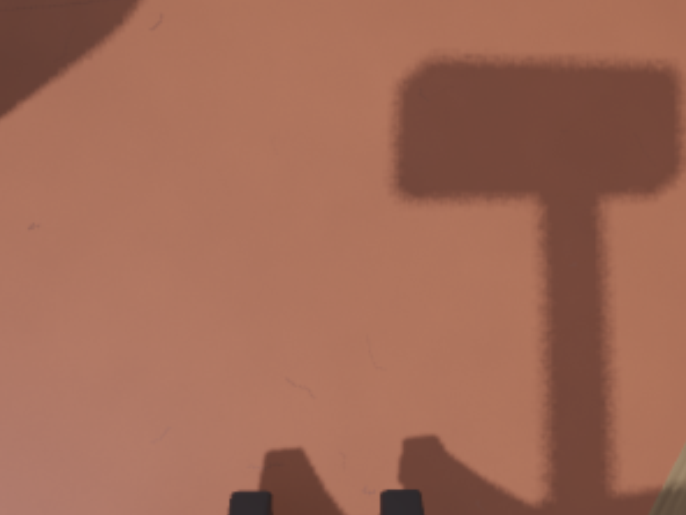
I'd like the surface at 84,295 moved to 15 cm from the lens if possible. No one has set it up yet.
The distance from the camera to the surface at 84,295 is 16.4 cm.
